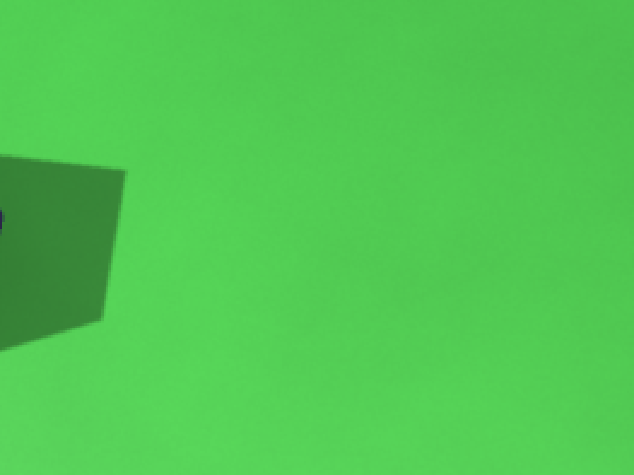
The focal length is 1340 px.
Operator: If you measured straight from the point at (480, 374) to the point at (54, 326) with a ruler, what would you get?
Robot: approximately 7 centimeters
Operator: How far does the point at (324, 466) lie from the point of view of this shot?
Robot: approximately 21.9 centimeters
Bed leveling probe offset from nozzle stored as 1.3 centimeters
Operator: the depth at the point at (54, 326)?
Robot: approximately 22.2 centimeters
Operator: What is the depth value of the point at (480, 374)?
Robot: approximately 22.5 centimeters
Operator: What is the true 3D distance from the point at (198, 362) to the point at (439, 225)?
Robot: approximately 4.6 centimeters
